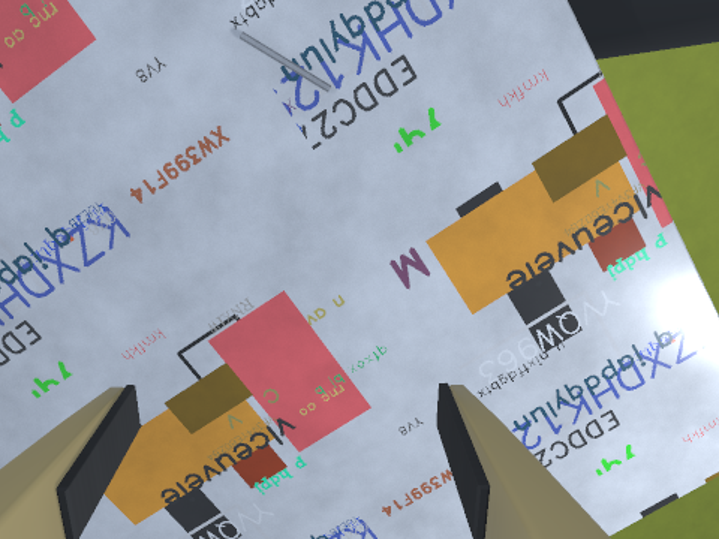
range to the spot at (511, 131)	14.5 inches
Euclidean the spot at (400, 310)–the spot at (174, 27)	9.3 inches
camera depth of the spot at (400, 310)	15.6 inches
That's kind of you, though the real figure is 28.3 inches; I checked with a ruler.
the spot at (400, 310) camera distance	28.3 inches
